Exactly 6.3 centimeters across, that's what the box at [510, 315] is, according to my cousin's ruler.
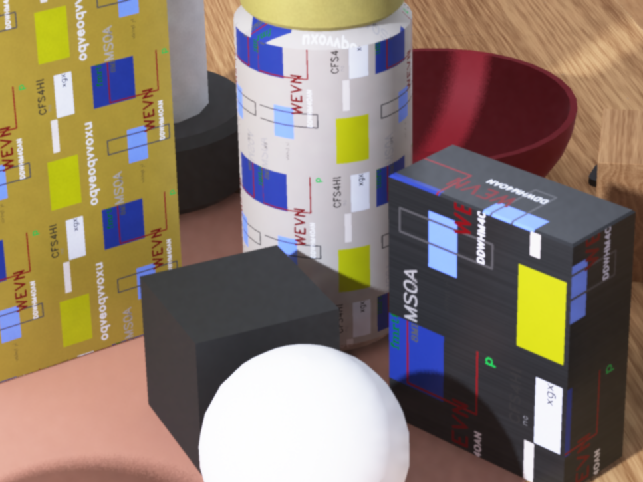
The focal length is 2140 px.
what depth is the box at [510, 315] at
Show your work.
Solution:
True size ≈ 6.3 cm (your figure)
Endpoints: (389, 313), (629, 327)
Size in the image = sqrt((629 - 389)^2 + (327 - 313)^2) = 240 px
Depth = focal length * true size / size in the image = 2140 * 6.3 / 240 = 56.2 cm
